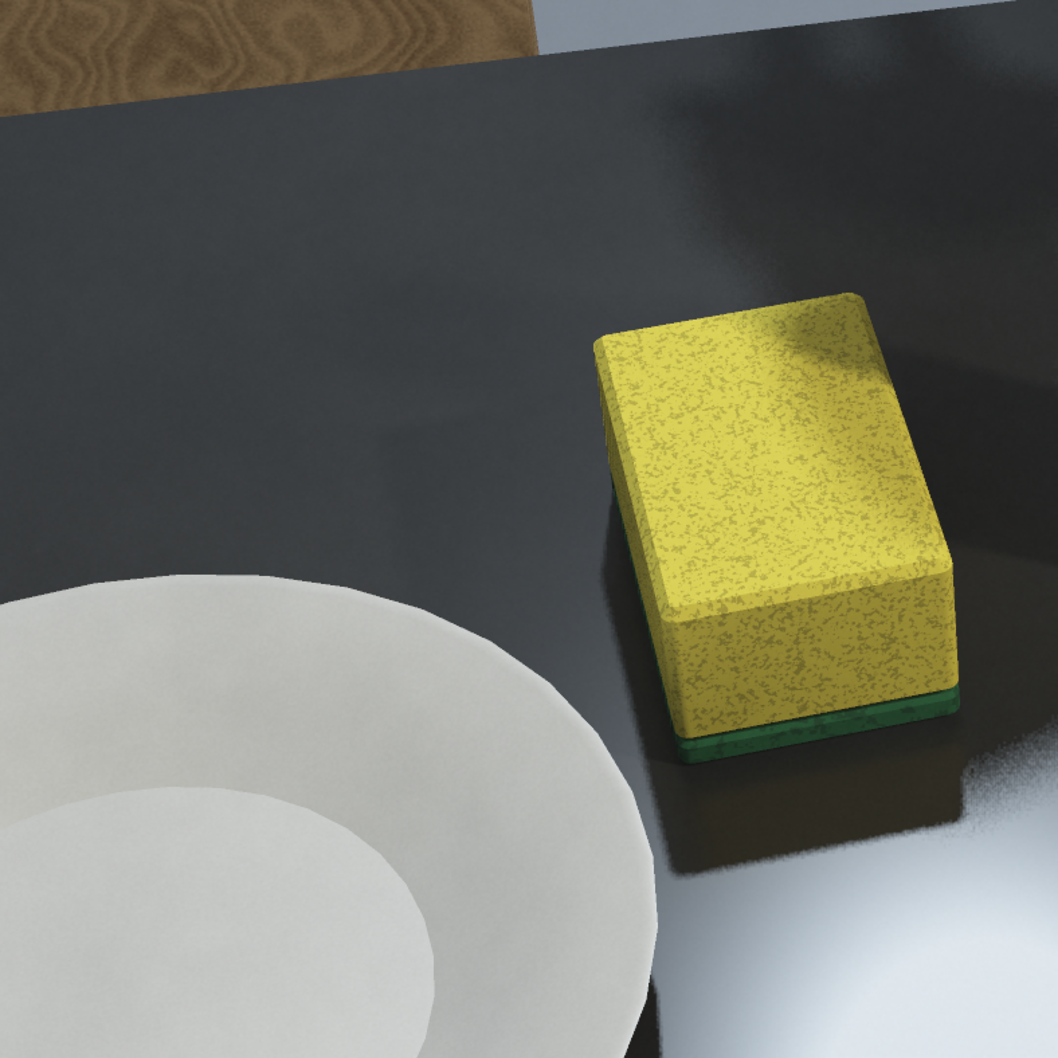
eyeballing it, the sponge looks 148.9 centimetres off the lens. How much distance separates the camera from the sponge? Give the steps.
True size: about 5.9 cm
Endpoints: (629, 553), (929, 495)
Size in pixels = sqrt((929 - 629)^2 + (553 - 495)^2) = 306 px
Focal length: about 3760 px
Distance = focal length * true size / size in pixels = 3760 * 5.9 / 306 = 72.5 cm
